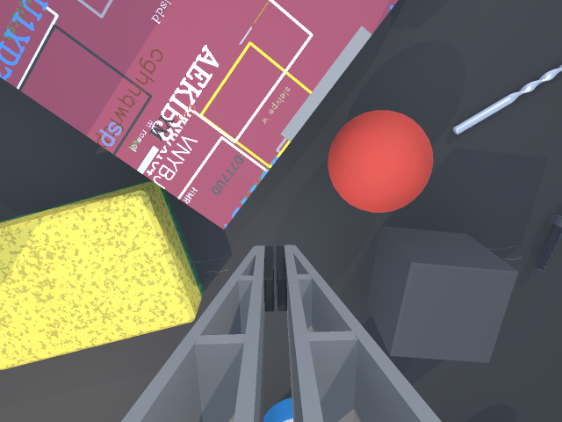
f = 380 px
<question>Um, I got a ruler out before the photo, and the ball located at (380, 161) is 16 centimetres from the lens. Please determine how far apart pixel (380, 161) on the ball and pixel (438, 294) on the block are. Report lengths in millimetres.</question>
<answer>70 millimetres</answer>
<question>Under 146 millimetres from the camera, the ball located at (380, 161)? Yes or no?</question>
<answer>no</answer>
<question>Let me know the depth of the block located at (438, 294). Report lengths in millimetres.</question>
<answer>177 millimetres</answer>
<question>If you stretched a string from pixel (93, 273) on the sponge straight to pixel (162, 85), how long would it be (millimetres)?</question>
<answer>101 millimetres</answer>
